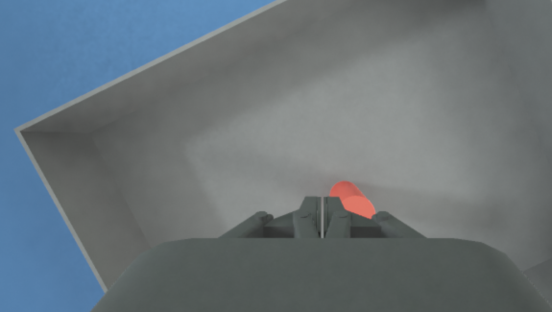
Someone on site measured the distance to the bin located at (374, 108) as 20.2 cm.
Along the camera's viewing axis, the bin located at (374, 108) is 20.2 cm out.
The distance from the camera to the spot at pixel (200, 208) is 21.6 cm.
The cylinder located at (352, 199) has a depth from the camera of 15 cm.
